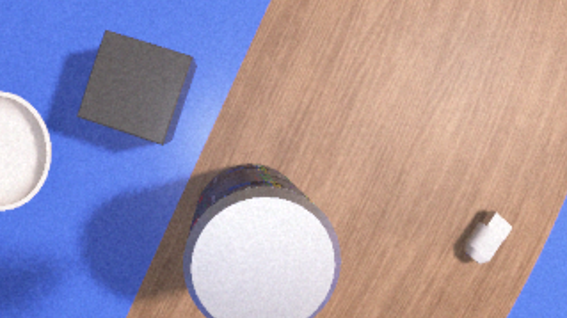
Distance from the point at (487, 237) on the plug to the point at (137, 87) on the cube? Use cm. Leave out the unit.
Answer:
26
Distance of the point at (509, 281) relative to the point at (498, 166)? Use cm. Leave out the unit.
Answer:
10
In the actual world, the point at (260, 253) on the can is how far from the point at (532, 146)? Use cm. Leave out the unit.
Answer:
25
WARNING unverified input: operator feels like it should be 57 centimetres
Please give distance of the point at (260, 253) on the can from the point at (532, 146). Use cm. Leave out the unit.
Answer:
25
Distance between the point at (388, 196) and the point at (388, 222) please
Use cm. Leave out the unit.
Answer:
2
